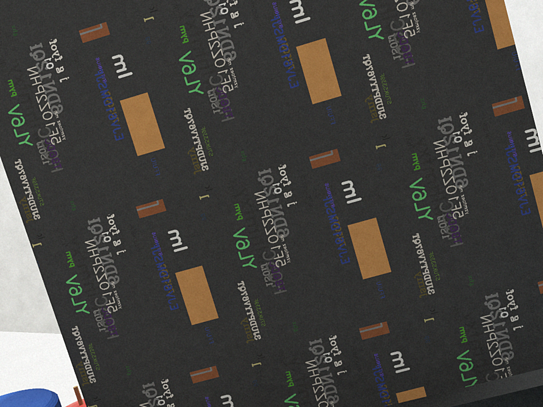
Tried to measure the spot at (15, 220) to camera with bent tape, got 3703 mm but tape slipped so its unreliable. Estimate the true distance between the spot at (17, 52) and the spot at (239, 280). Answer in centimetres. 11.9 cm
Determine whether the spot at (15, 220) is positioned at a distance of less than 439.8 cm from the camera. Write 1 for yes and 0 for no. 1
